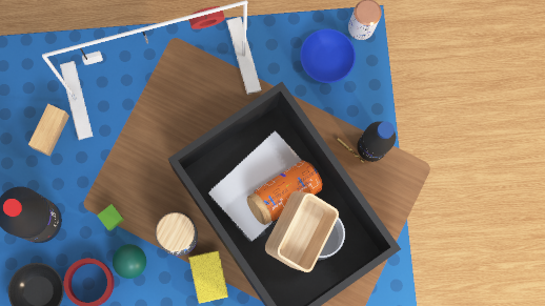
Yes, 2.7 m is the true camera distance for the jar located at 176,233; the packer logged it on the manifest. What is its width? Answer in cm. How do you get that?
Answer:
Distance ≈ 270.0 cm (given)
Opposite edges: (161, 218), (192, 249)
Span in the image = √((192 − 161)² + (249 − 218)²) = 44 px
Focal length ≈ 1210 px
True span = distance × span in the image ÷ focal length = 270.0 × 44 ÷ 1210 = 9.8 cm
